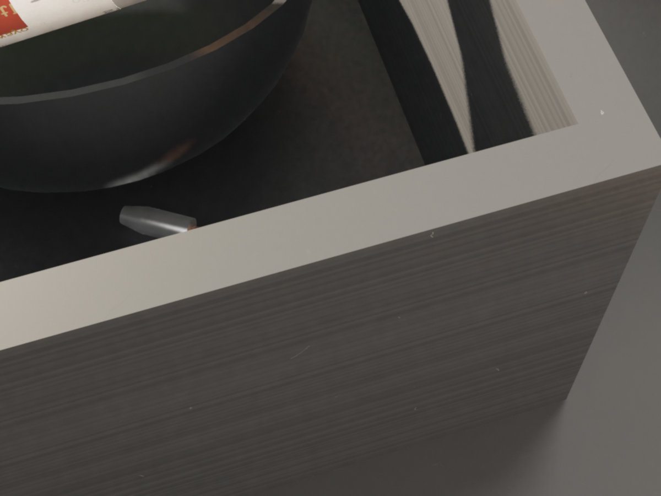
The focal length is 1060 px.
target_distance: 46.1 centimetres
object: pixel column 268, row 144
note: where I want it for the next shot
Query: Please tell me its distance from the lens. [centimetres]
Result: Approx. 33.4 cm
